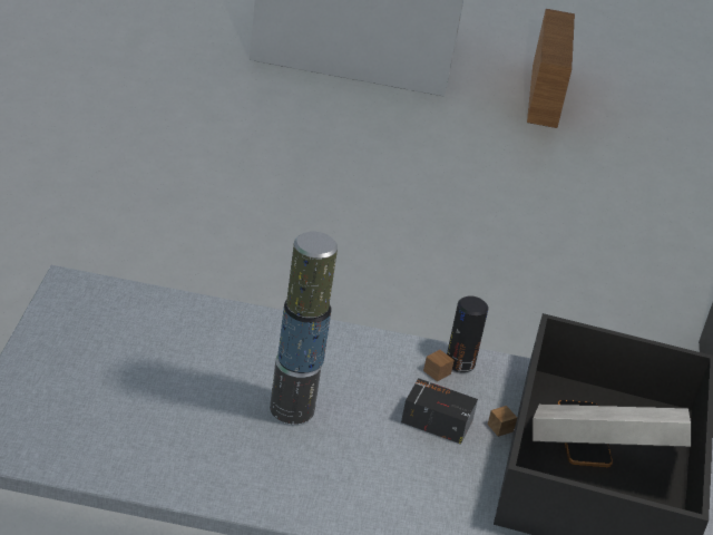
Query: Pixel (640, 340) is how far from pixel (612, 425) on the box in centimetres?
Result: Approximately 24 cm.
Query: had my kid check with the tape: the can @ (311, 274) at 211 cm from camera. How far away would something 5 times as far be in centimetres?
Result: 1055 cm.
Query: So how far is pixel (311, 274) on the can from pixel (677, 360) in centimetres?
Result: Approximately 69 cm.
